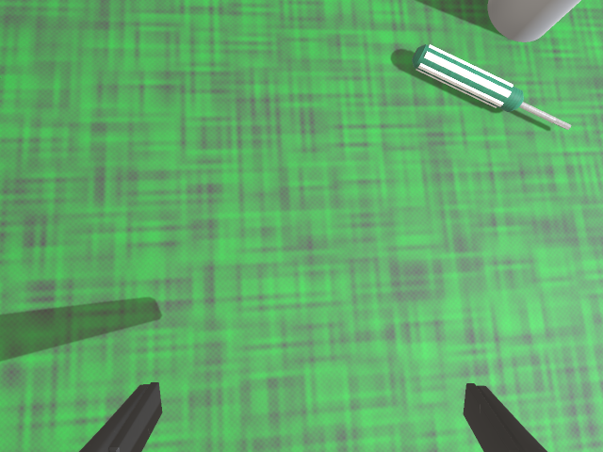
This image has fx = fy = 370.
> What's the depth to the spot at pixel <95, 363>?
0.183 meters.
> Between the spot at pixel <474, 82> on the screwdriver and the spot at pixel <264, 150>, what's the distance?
0.128 meters.
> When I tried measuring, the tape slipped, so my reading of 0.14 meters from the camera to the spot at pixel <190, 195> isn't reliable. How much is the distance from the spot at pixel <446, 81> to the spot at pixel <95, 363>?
0.246 meters.
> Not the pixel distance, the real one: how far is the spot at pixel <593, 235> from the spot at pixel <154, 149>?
0.259 meters.
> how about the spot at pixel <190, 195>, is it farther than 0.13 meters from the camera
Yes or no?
Yes.
